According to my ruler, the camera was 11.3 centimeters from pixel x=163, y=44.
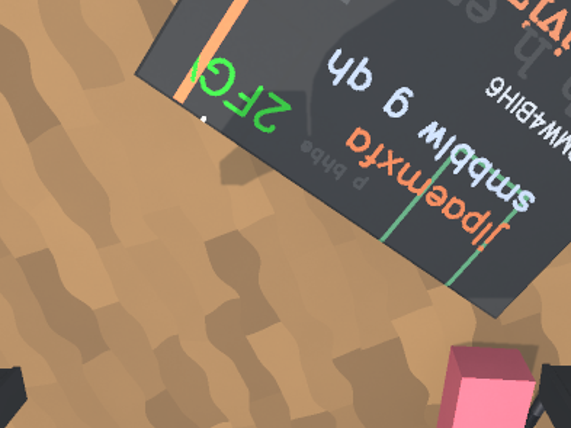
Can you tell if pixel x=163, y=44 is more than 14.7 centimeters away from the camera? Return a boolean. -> False
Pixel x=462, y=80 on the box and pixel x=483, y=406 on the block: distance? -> I get 12.8 centimeters.
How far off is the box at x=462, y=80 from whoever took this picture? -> It's 11.1 centimeters away.
